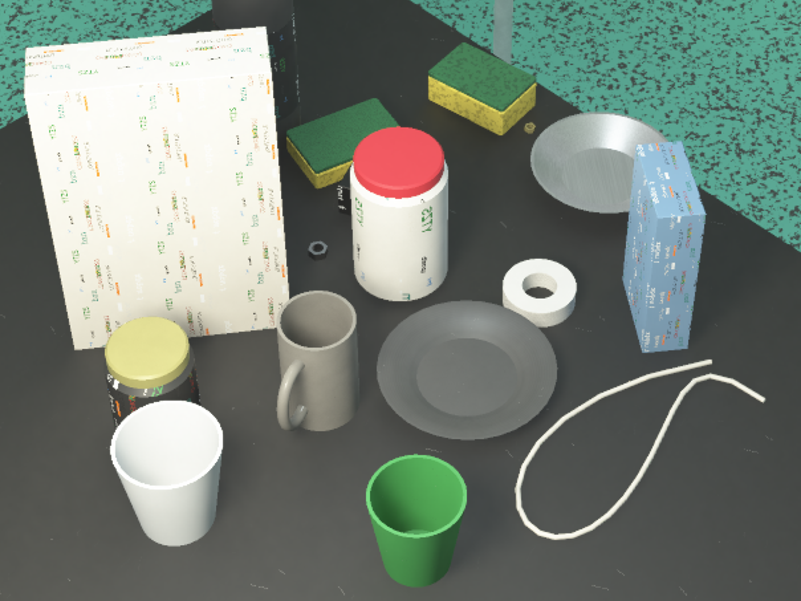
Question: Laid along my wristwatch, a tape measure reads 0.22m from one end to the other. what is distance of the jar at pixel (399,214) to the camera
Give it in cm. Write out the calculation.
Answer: Physical size ≈ 15.9 cm
Edge pixels: (399, 128), (399, 300)
Apparent size = 300 - 128 = 172 px
Focal length ≈ 1870 px
Depth = focal length × physical size / apparent size = 1870 × 15.9 / 172 = 172.9 cm
